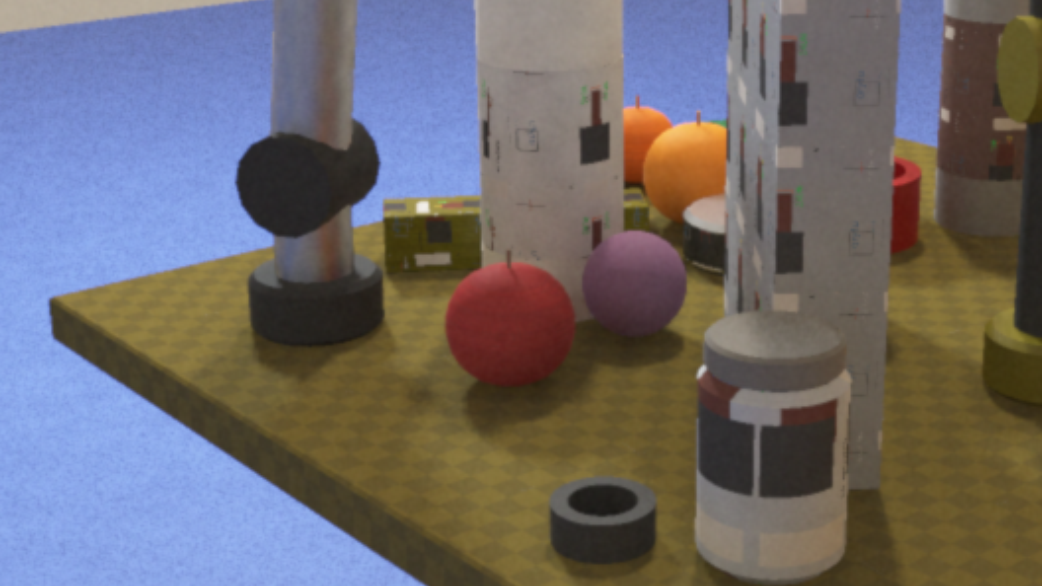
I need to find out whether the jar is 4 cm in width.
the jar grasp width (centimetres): 6
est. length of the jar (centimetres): 12
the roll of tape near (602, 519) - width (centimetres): 5
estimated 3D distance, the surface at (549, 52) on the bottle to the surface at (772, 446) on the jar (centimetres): 35
